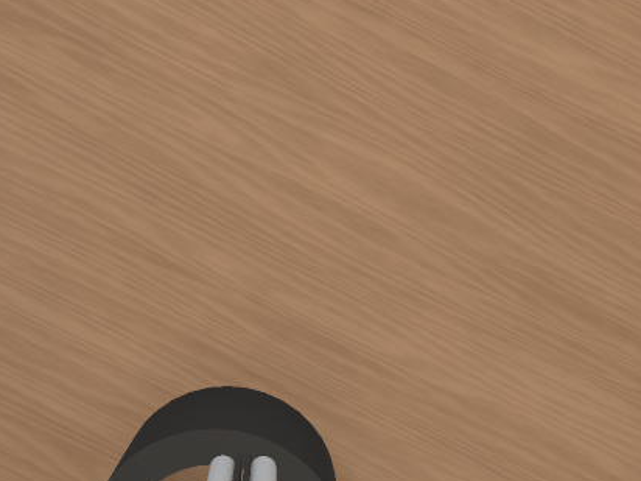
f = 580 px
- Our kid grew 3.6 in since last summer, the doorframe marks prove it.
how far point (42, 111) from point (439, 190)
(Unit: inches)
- Around 7.2 in.
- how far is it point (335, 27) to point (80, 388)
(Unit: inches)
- Around 8.1 in.
